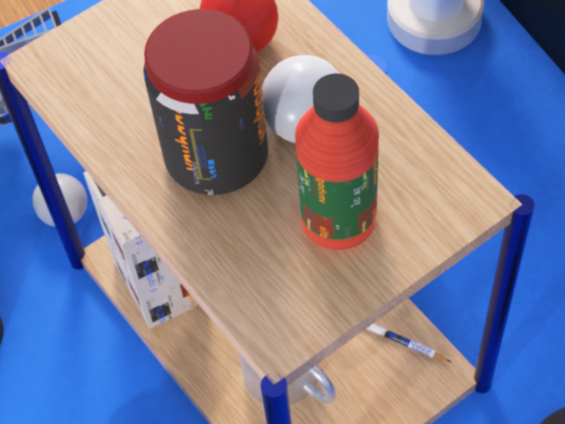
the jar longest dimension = 140 mm
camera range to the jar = 820 mm
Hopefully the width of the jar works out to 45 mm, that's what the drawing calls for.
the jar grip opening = 78 mm
